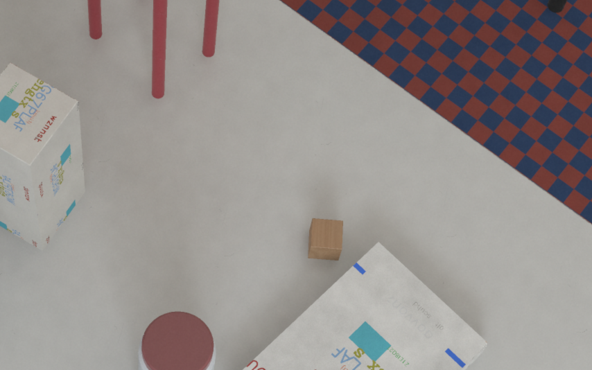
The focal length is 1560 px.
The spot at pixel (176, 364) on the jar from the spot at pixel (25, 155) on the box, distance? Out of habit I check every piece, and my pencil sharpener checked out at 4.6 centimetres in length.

The segment joining the spot at pixel (176, 364) on the jar and the spot at pixel (25, 155) on the box has a length of 22 centimetres.

